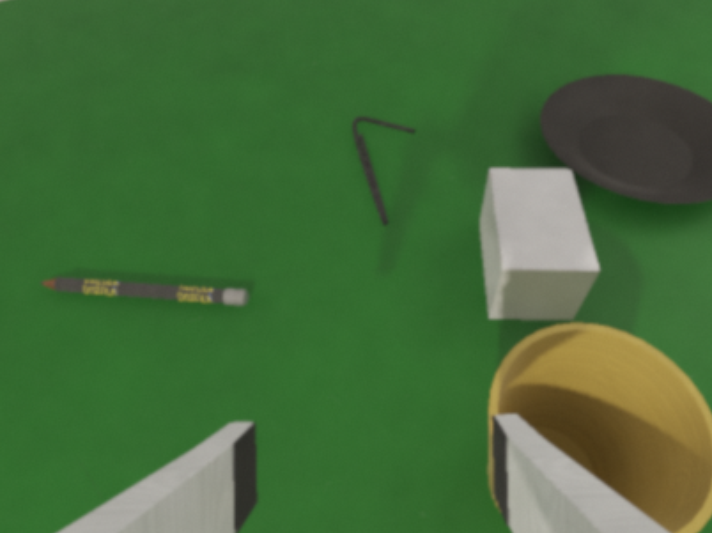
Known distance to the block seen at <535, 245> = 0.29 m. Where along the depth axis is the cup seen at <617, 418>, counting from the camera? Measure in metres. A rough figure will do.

0.23

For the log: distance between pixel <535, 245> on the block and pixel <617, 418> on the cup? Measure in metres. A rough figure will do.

0.11

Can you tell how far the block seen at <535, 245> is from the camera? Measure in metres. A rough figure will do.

0.29

